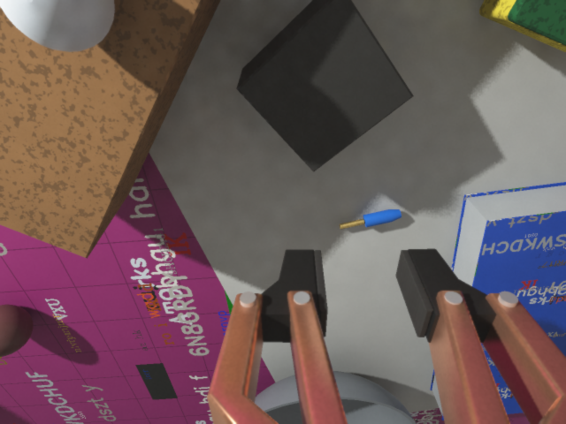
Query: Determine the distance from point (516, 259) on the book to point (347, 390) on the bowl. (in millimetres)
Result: It's about 166 millimetres.
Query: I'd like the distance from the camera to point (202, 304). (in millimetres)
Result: It's roughly 301 millimetres from the lens.
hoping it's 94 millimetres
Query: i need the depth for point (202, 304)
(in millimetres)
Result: About 301 millimetres.
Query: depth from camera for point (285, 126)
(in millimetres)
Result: Maybe 170 millimetres.
